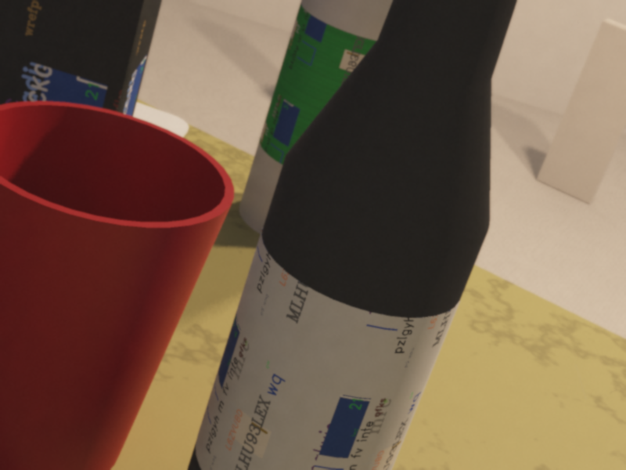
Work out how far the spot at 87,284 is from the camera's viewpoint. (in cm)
I'd estimate 34 centimetres.

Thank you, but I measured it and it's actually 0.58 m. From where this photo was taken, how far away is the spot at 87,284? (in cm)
58 centimetres, going by the figure you gave.

